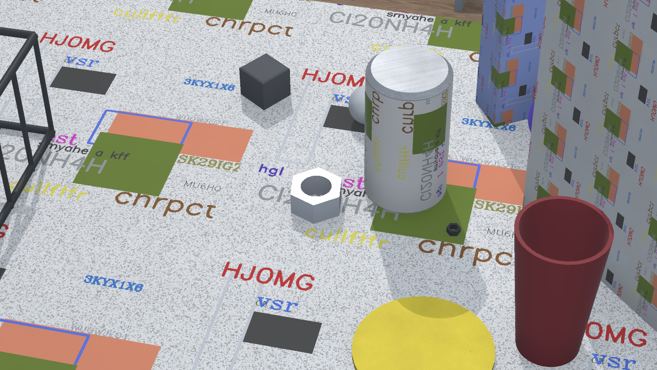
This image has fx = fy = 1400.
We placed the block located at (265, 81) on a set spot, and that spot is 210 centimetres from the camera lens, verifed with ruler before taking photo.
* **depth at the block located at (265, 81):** 210 centimetres
